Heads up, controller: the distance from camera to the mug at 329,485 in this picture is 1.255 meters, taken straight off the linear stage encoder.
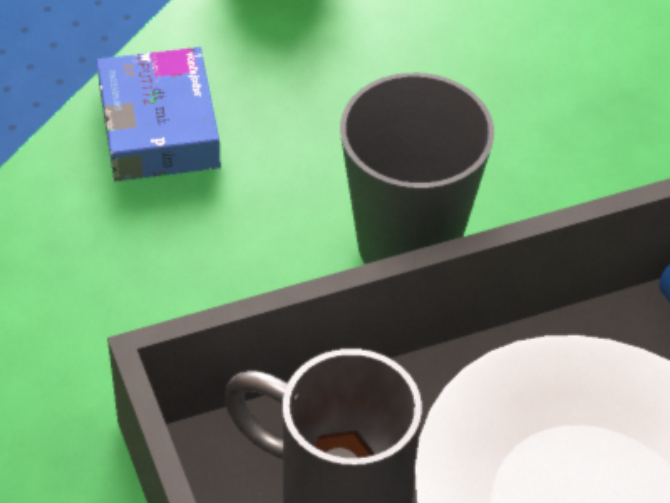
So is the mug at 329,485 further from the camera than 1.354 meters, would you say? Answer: No.
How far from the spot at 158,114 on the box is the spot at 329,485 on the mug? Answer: Roughly 0.391 meters.
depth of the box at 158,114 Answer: Roughly 1.524 meters.
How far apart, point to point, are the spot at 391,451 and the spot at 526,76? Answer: Roughly 0.467 meters.
